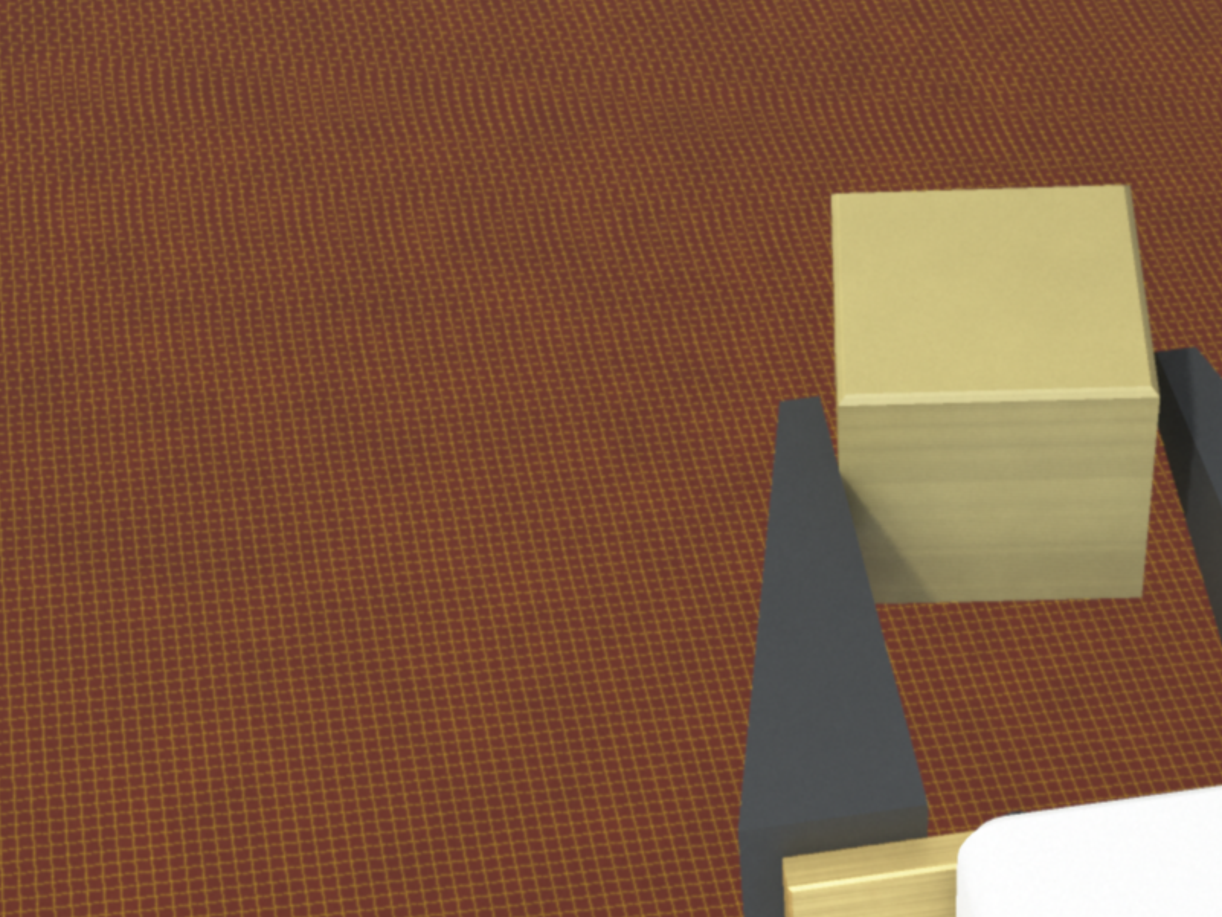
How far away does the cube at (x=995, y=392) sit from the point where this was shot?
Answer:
About 0.456 metres.
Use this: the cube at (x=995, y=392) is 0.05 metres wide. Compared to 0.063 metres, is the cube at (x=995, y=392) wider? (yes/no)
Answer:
no
